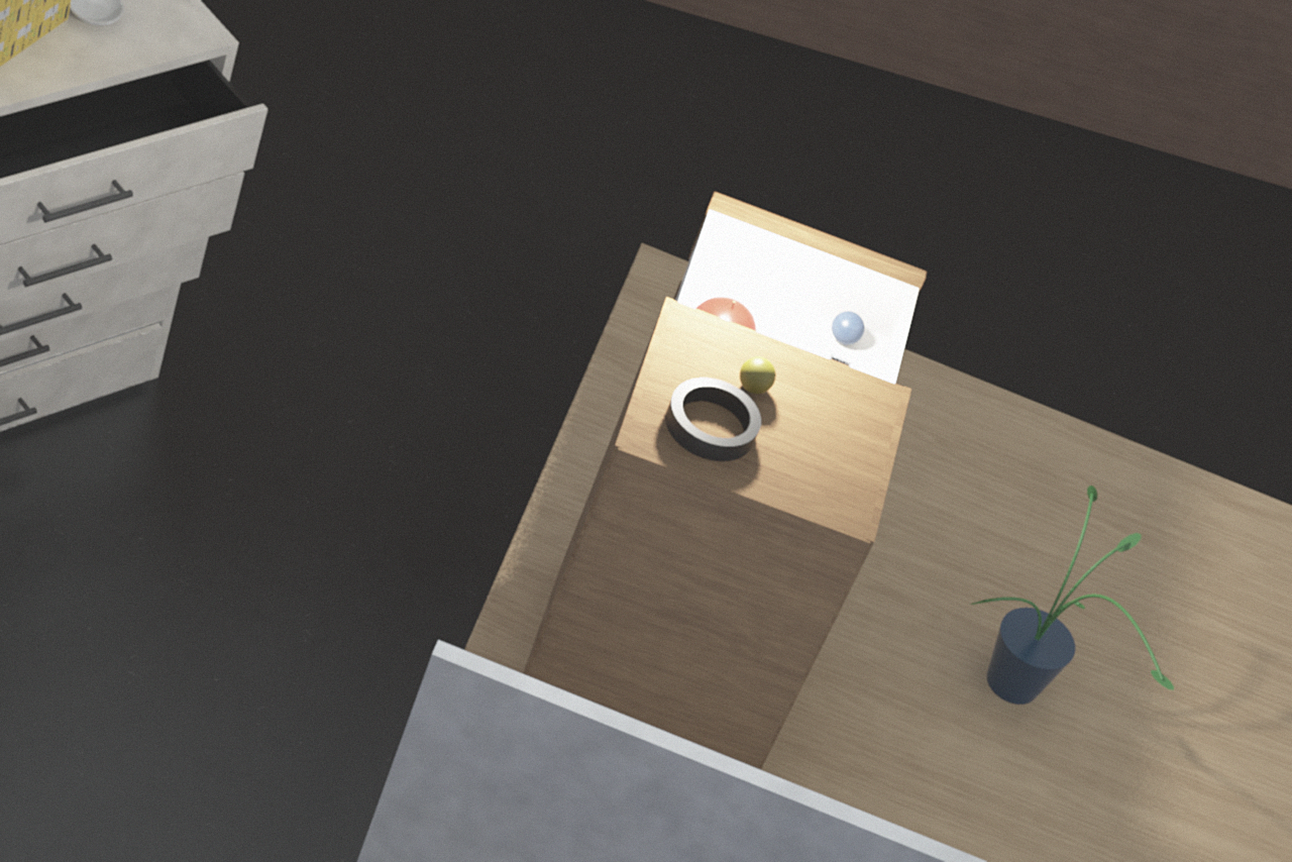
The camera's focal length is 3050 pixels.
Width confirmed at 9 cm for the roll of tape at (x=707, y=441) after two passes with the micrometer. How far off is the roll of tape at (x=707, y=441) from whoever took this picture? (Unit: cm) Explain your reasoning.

Physical size ≈ 9.0 cm (given)
Opposite edges: (670, 400), (755, 438)
Apparent size = √((755 − 670)² + (438 − 400)²) = 93 px
Depth = focal length × physical size / apparent size = 3050 × 9.0 / 93 = 295.2 cm
